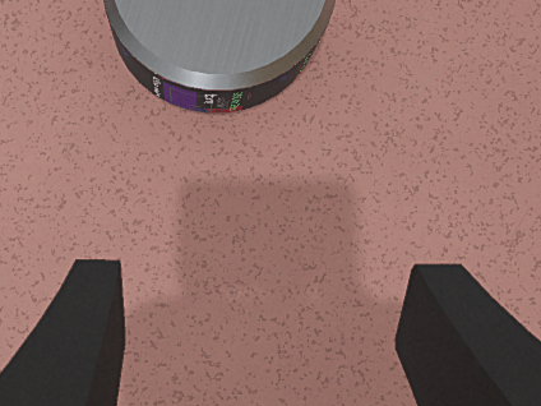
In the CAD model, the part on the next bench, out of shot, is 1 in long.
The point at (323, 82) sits 9.4 in from the camera.
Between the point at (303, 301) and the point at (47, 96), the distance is 5.1 in.
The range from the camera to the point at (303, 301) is 8.8 in.
